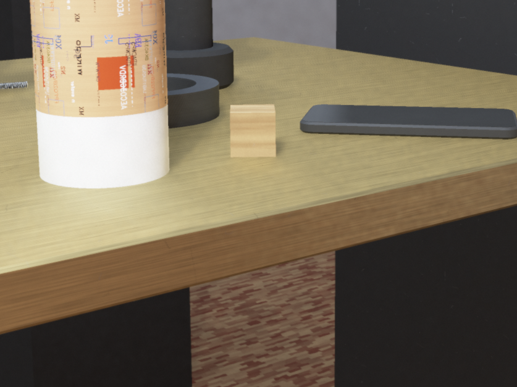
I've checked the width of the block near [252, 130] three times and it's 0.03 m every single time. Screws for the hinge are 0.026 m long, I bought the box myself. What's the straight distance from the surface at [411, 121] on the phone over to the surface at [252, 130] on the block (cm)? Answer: The segment joining the surface at [411, 121] on the phone and the surface at [252, 130] on the block has a length of 13.7 cm.
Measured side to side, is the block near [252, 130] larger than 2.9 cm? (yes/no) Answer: yes
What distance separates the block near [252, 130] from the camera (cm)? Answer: The range from the camera to the block near [252, 130] is 67.9 cm.
